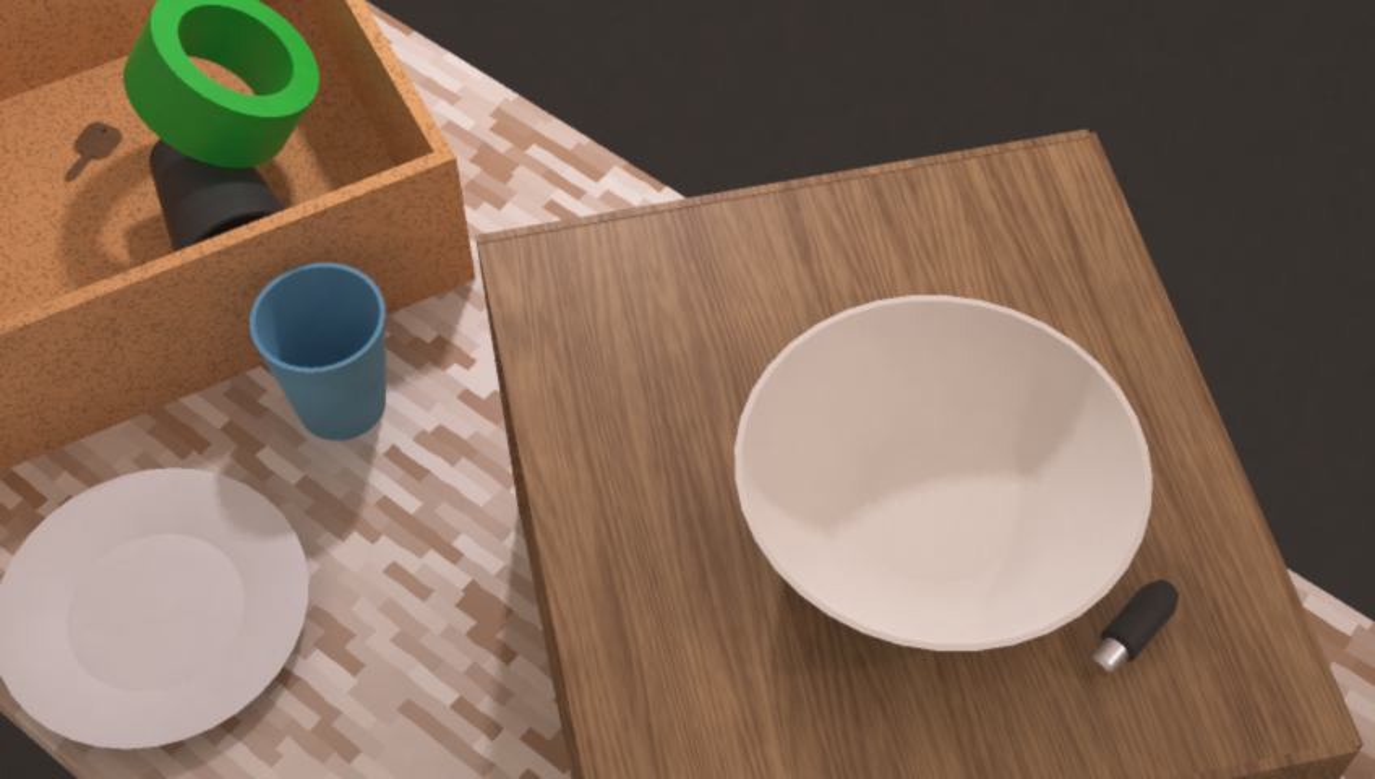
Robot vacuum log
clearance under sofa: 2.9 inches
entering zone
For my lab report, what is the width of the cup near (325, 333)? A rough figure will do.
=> 3 inches.
